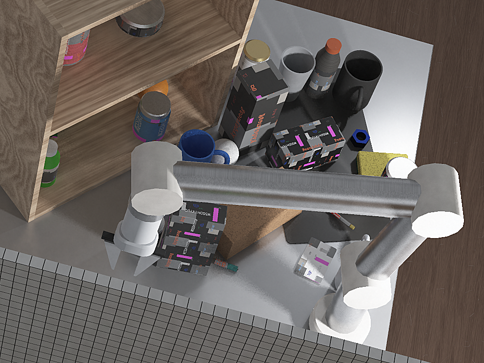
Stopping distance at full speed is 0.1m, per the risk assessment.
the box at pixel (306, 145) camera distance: 3.1m
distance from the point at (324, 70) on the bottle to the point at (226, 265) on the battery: 0.5m
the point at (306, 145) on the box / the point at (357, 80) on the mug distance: 0.2m
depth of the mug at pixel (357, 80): 3.2m
